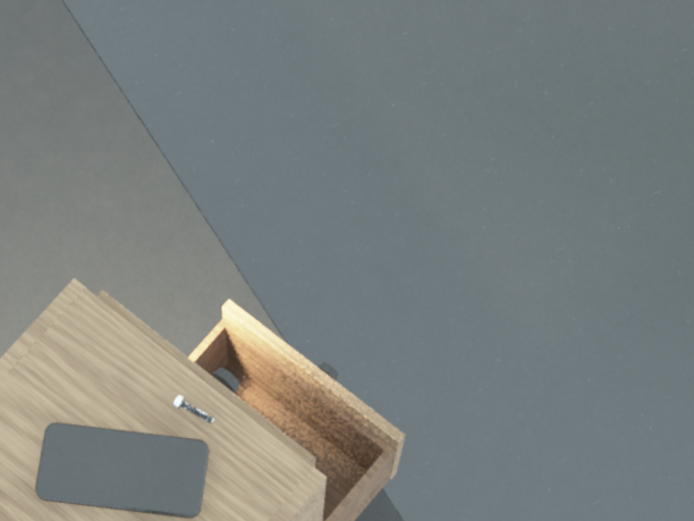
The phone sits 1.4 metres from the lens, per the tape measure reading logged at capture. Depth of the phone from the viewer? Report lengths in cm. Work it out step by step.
Depth: about 140.0 cm, as given
So the depth is 140.0 cm.
